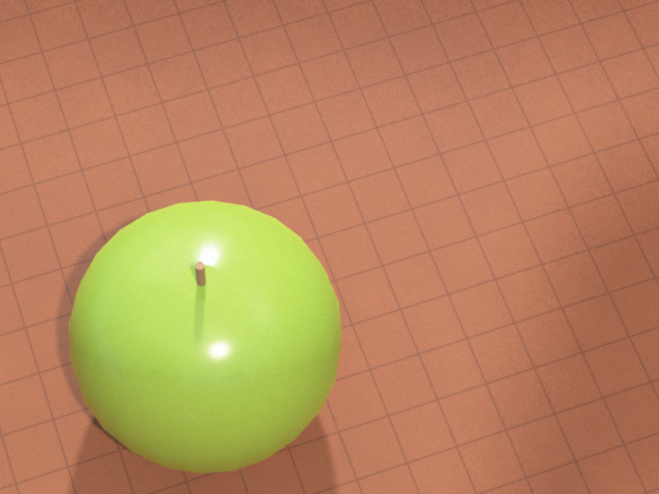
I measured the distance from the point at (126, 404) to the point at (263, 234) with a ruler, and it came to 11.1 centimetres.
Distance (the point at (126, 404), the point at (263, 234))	11.1 centimetres
